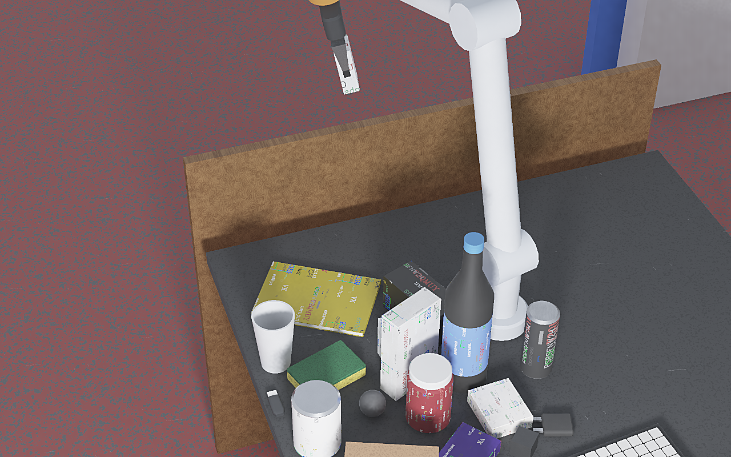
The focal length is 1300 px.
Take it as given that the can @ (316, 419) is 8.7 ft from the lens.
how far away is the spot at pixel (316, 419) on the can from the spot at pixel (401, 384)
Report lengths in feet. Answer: 0.9 ft
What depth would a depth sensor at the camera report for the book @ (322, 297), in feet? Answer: It's 10.2 ft away.
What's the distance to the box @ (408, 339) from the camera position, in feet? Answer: It's 9.1 ft away.
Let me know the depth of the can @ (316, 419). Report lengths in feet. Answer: The camera is 8.7 ft from the can @ (316, 419).
